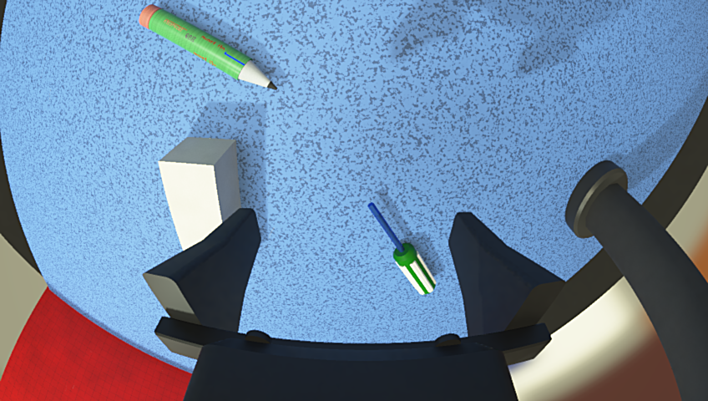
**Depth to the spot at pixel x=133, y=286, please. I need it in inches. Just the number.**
10.3

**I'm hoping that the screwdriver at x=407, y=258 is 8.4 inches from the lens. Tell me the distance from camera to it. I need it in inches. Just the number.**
8.1

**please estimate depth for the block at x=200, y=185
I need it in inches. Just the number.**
5.5

